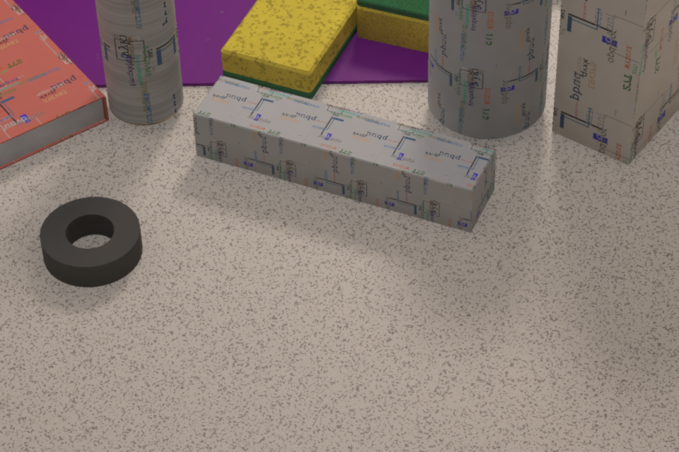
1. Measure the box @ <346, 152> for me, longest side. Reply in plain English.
Somewhere around 0.21 m.
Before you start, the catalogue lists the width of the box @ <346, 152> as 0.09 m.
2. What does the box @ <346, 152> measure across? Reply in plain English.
No need to estimate: it's 0.09 m.
